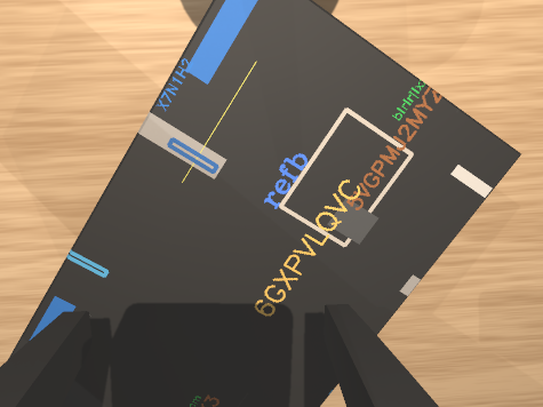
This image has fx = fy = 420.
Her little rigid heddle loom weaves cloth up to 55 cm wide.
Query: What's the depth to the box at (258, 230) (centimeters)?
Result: 15.1 centimetres
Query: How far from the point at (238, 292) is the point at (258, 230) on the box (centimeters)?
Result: 2.6 centimetres
